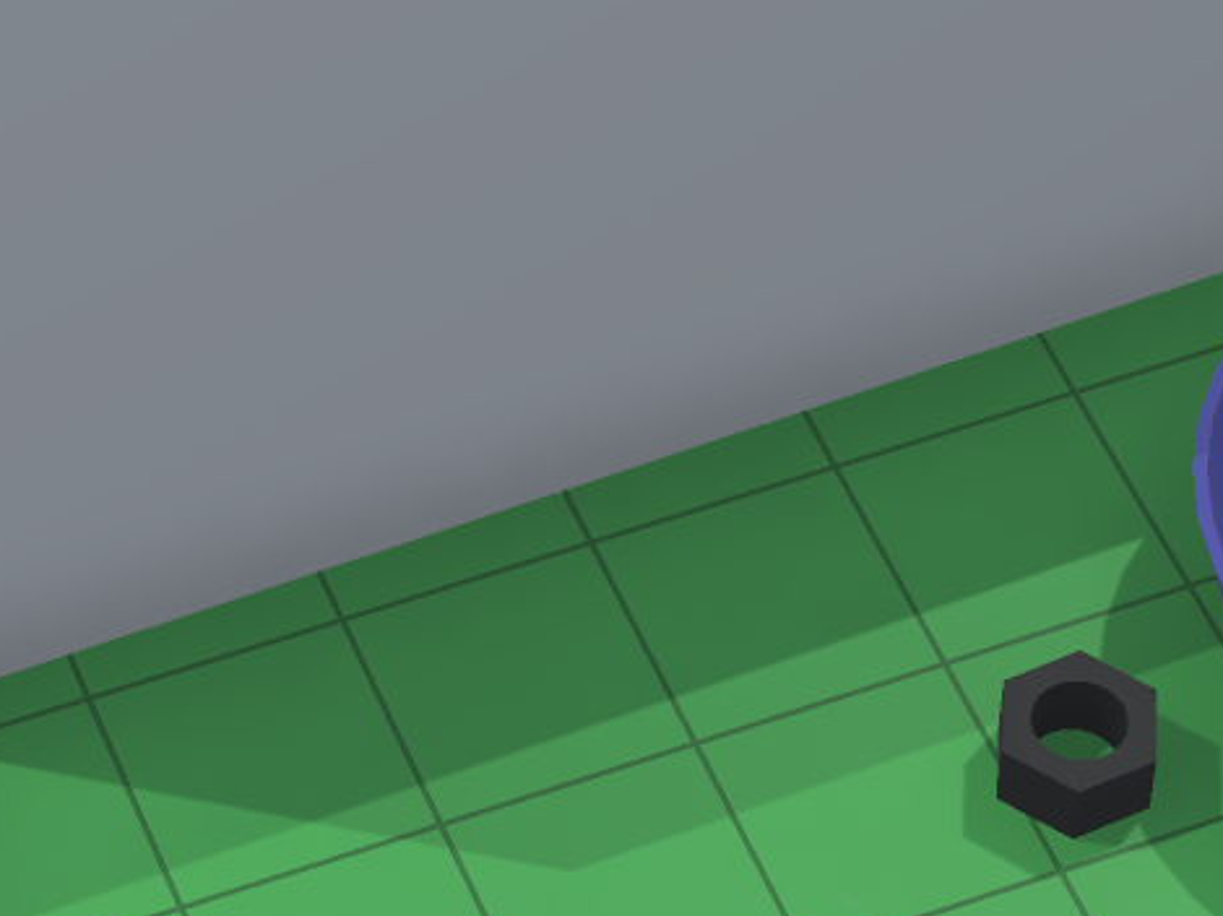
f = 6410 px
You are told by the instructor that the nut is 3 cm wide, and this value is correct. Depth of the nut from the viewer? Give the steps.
Physical span: about 3.0 cm (your figure)
Edges: (997, 745), (1154, 745)
Span in pixels = 1154 - 997 = 157 px
Depth = focal length * physical span / span in pixels = 6410 * 3.0 / 157 = 122.5 cm
